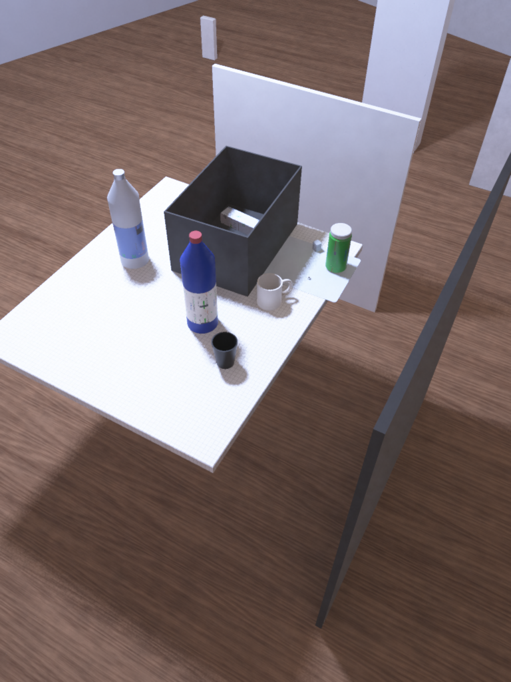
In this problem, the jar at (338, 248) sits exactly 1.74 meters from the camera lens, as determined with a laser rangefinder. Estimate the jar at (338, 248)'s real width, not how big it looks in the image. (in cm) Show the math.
Distance: about 174.0 cm (your figure)
Edge pixels: (327, 246), (349, 249)
Apparent size = sqrt((349 - 327)^2 + (249 - 246)^2) = 22 px
Focal length: about 590 px
Real size = distance * apparent size / focal length = 174.0 * 22 / 590 = 6.5 cm
